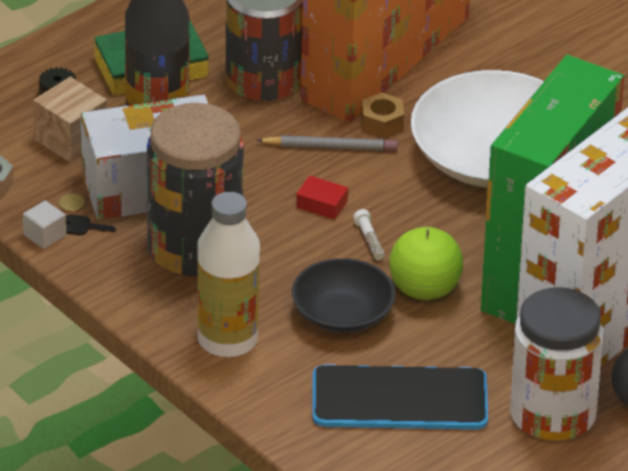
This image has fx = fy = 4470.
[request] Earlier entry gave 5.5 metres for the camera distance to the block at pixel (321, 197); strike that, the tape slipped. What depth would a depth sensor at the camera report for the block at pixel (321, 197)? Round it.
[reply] Approximately 4.1 metres.
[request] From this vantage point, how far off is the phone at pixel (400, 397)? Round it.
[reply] Approximately 3.9 metres.
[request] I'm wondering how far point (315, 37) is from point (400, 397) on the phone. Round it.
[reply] Approximately 0.4 metres.
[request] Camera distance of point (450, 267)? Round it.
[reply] Approximately 4 metres.
